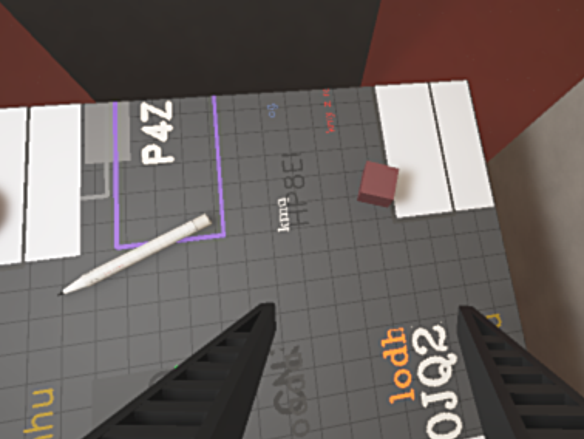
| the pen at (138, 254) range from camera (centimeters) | 42 |
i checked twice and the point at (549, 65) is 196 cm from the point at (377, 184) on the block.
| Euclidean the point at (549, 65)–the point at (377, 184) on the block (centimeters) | 196 |
